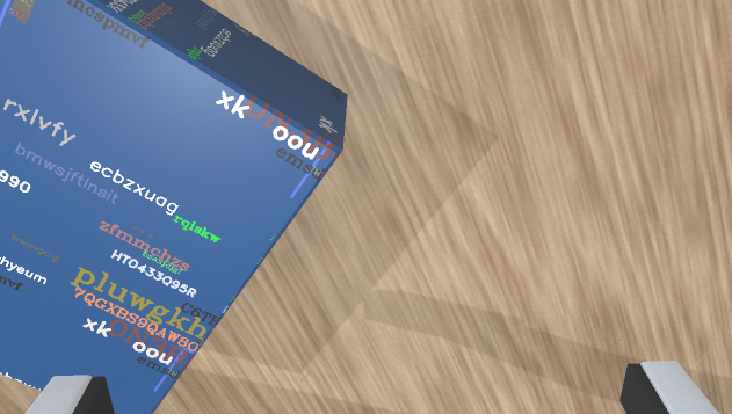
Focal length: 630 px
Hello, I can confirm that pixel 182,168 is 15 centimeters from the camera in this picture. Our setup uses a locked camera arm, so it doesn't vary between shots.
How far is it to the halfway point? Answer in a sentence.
That comes to 7.5 centimeters.
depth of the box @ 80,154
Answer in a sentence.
The camera is 14.8 centimeters from the box @ 80,154.
